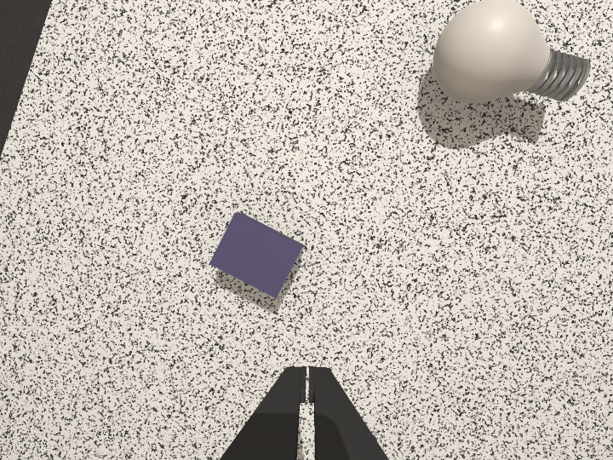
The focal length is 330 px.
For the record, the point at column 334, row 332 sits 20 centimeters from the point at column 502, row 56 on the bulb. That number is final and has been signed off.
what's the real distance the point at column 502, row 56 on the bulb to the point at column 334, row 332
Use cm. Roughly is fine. You said it's 20 centimeters.
